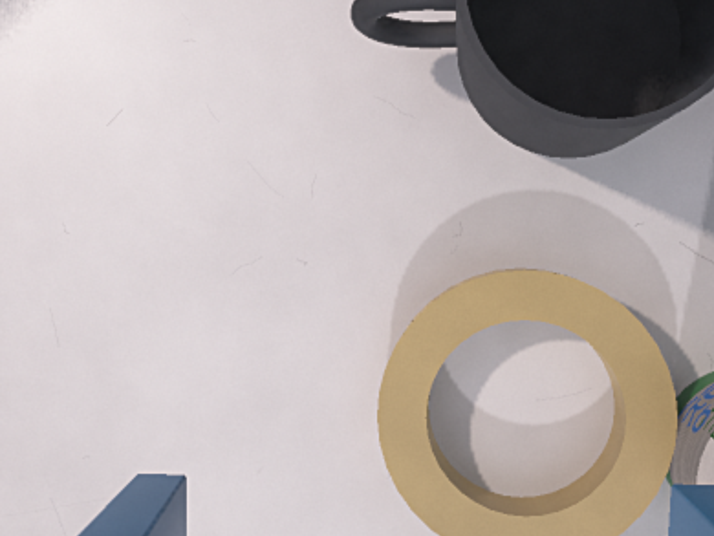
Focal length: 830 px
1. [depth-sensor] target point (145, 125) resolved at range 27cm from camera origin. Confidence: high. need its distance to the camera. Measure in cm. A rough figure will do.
27cm.
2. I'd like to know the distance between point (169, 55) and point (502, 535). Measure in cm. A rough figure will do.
About 18cm.
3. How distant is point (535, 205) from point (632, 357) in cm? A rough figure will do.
About 5cm.
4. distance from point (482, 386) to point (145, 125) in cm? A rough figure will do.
About 14cm.
